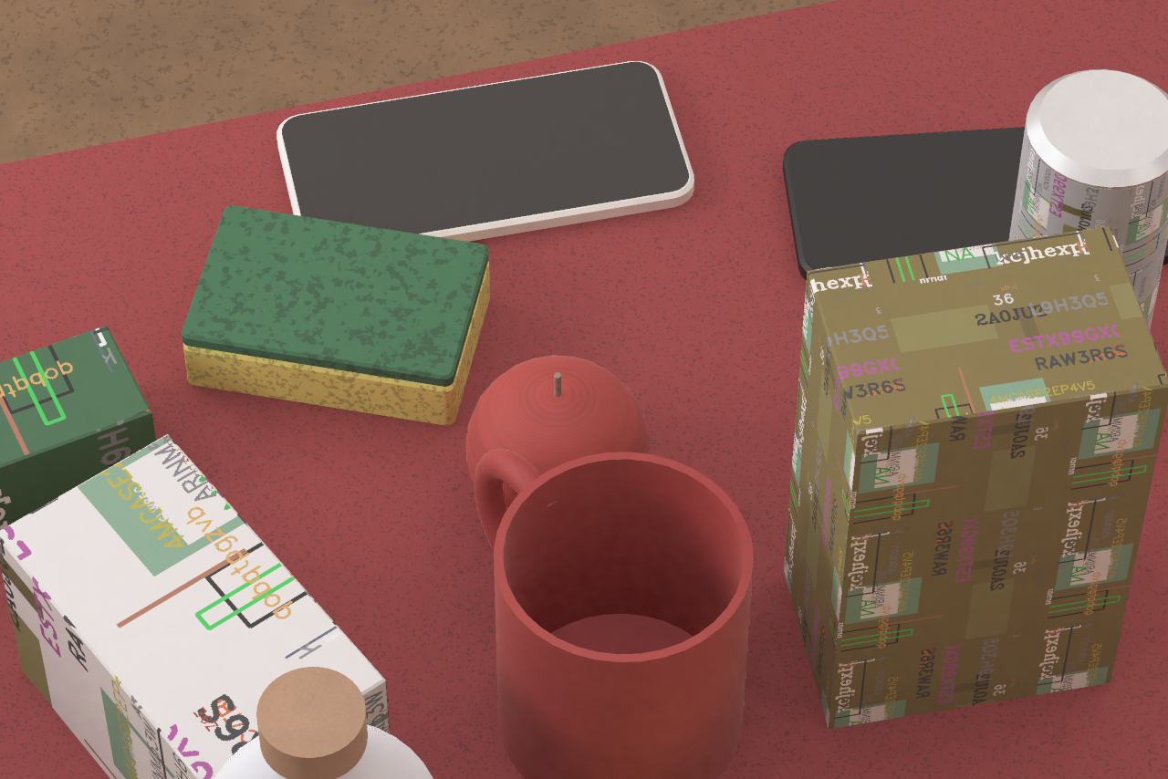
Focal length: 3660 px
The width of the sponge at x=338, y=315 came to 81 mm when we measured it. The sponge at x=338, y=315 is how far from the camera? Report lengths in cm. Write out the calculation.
True span = 8.1 cm (from the question)
Edge pixels: (321, 405), (350, 223)
Span in the image = sqrt((350 - 321)^2 + (405 - 223)^2) = 184 px
Depth = focal length * true span / span in the image = 3660 * 8.1 / 184 = 161.1 cm
